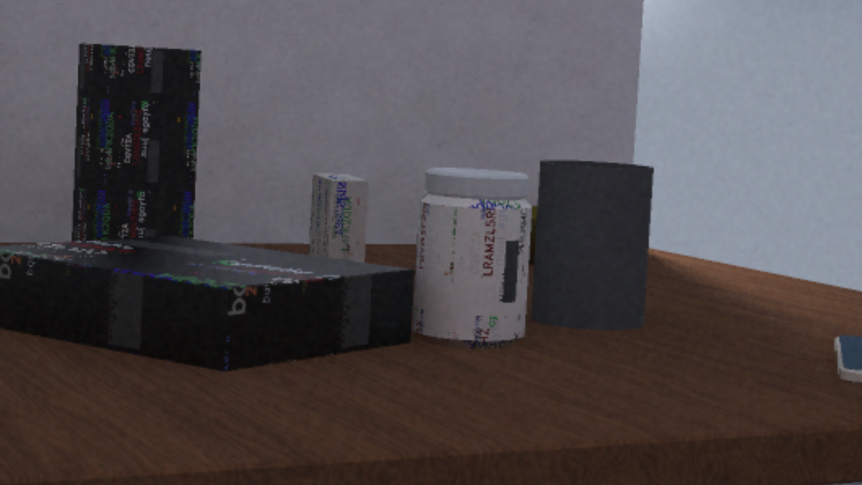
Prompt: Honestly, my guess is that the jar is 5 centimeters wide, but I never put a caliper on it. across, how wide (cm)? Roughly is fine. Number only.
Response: 7

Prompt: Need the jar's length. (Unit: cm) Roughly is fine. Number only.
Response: 11

